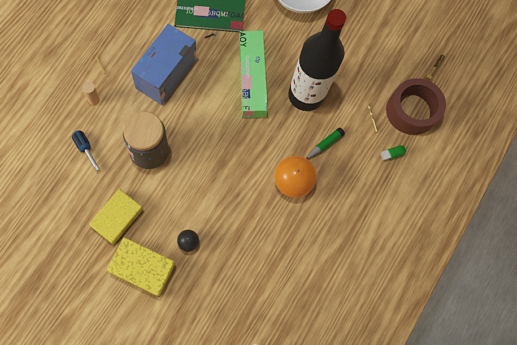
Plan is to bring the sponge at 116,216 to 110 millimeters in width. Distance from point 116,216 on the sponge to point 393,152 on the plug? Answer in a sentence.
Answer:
From point 393,152 on the plug to point 116,216 on the sponge it is 565 millimeters.
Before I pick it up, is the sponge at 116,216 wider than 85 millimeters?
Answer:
Nope
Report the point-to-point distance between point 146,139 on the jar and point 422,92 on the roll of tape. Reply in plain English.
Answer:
Straight-line distance, point 146,139 on the jar to point 422,92 on the roll of tape: 583 millimeters.
